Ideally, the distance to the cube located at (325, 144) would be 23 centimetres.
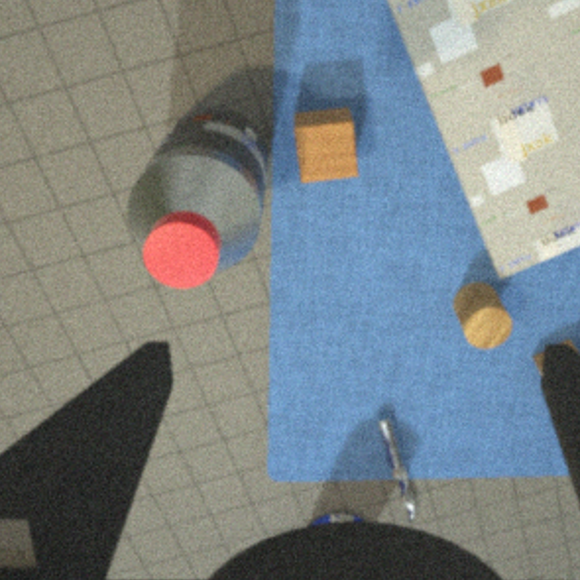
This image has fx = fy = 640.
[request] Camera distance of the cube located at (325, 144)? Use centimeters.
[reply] ~34.6 cm
